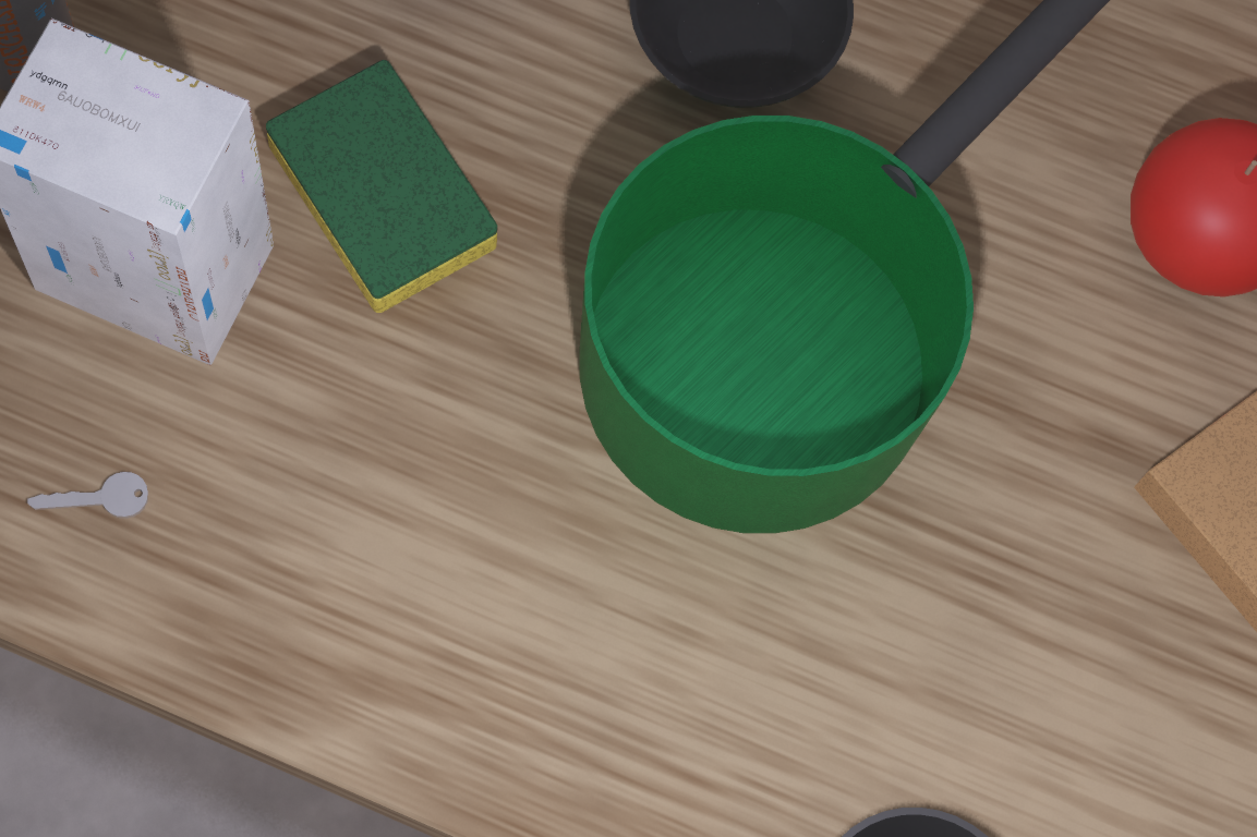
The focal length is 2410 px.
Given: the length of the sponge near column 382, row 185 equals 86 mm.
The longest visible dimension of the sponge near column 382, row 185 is 86 mm.
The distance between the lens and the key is 882 mm.
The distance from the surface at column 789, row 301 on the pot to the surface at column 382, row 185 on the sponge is 160 mm.
